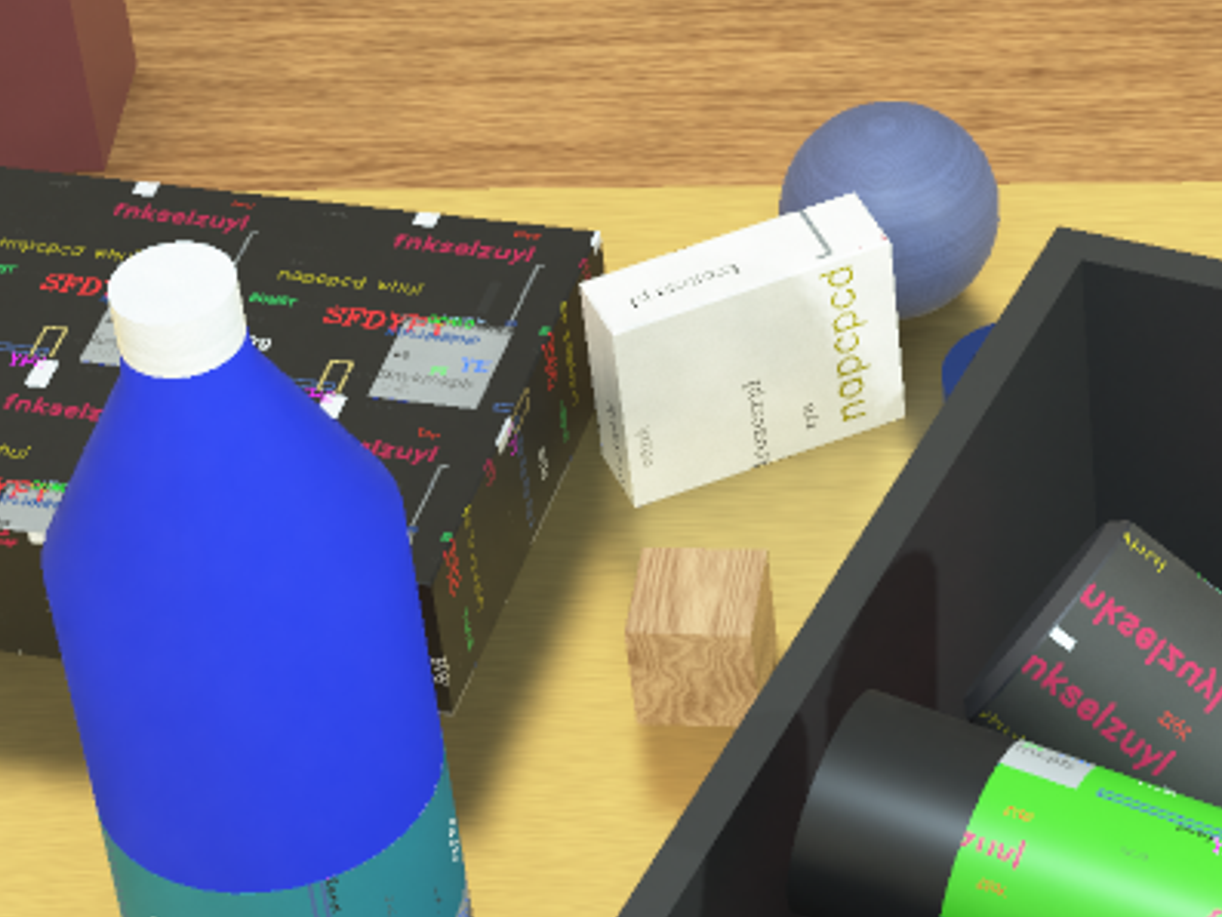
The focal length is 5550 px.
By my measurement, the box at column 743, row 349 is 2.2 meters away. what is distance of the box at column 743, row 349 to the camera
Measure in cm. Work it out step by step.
Distance = 220.0 cm (from the question)
No estimate is needed, so the answer is 220.0 cm.
